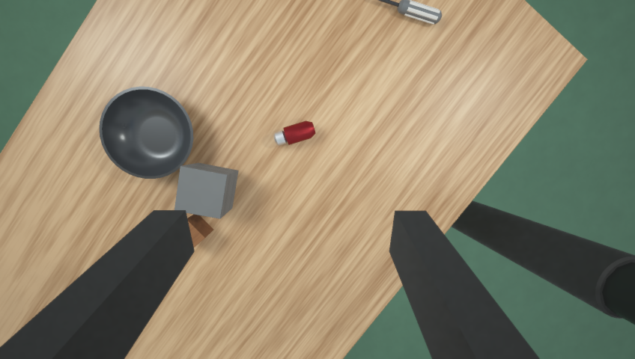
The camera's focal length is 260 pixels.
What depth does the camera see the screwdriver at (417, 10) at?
30 centimeters
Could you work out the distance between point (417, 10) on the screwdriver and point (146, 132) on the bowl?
34.5 centimeters
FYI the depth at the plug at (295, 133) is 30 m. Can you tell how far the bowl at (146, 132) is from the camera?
31.4 centimeters
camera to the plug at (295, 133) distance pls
I think there's been a mix-up: it looks like 30.5 centimeters, not 30 m.
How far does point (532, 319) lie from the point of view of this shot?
121.2 centimeters
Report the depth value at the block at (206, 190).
28.2 centimeters
